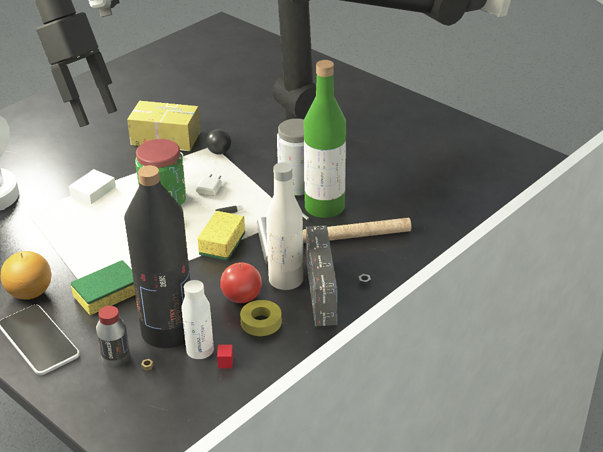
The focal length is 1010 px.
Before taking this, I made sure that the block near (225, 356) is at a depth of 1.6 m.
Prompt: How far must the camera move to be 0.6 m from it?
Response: 1 m

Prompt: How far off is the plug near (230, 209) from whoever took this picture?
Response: about 1.9 m

